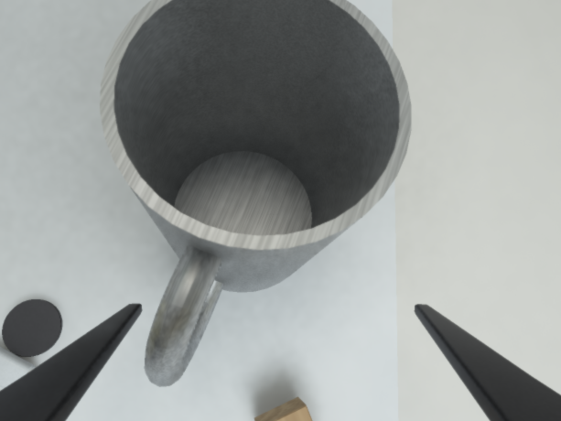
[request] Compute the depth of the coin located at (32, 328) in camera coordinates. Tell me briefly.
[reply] 181mm, roughly.
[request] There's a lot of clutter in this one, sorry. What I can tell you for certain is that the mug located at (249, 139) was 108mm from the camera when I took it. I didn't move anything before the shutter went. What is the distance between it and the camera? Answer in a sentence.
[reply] That's given as 108mm.
